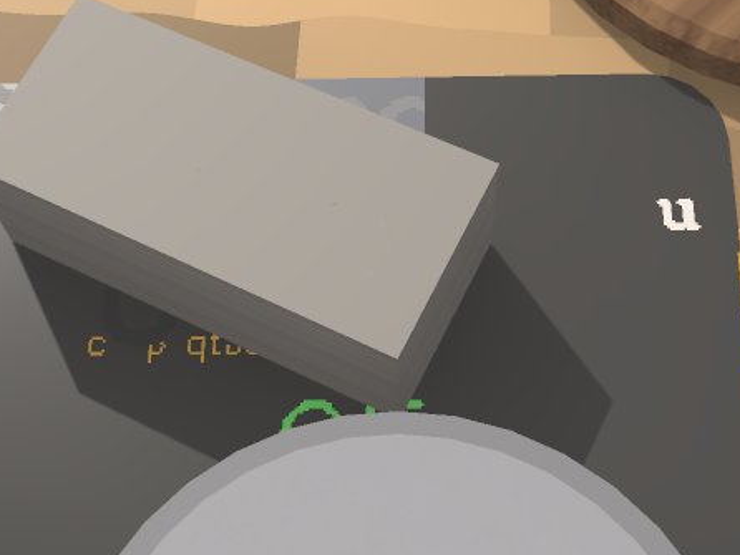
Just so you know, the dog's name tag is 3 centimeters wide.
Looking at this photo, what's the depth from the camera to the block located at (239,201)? Approximately 26 centimeters.
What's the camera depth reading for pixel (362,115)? Close to 26 centimeters.
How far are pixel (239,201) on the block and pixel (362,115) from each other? Around 3 centimeters.
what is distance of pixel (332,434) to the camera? Pixel (332,434) sits about 16 centimeters away.
